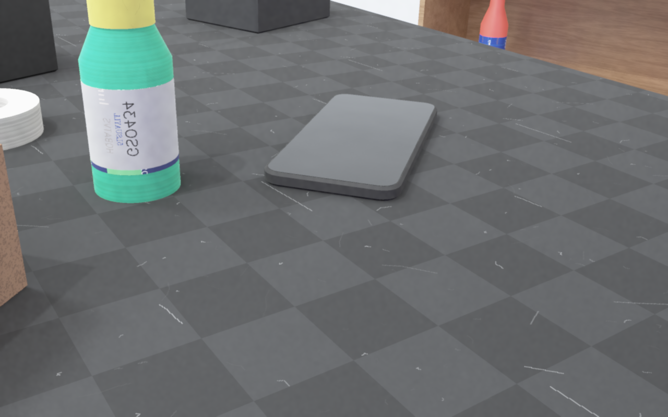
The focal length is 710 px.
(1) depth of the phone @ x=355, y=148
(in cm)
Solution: About 40.9 centimetres
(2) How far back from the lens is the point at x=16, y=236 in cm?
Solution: About 27 centimetres
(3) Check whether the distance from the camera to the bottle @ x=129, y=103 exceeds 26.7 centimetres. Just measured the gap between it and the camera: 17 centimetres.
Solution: No
